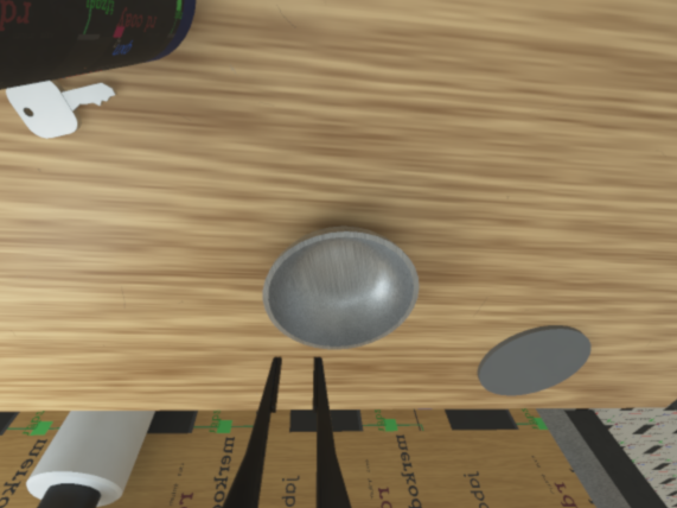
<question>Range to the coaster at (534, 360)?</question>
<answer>Somewhere near 270 mm.</answer>
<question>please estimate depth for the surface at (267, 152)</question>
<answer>That's 157 mm.</answer>
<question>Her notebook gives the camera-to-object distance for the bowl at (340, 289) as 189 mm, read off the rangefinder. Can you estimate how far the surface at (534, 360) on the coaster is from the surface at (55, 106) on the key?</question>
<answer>Straight line: 322 mm.</answer>
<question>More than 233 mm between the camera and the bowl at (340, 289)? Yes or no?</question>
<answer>no</answer>
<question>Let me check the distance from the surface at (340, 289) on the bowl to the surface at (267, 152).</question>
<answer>Straight line: 88 mm.</answer>
